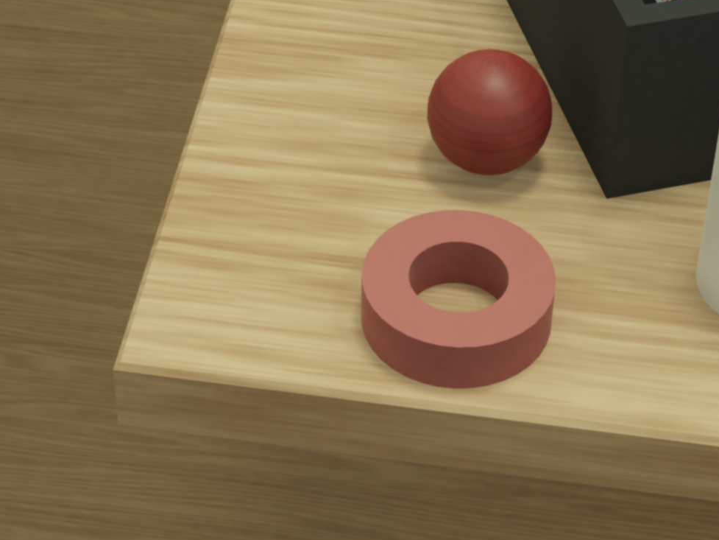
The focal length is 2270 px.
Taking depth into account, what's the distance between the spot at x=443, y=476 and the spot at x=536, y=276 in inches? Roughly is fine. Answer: 32 inches
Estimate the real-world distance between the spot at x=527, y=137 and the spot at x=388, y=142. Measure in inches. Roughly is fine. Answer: 2 inches
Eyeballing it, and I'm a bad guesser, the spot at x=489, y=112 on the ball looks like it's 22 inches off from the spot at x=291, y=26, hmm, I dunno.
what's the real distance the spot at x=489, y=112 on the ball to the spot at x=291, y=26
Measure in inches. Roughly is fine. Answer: 5 inches
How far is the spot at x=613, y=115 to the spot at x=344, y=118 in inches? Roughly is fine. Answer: 4 inches
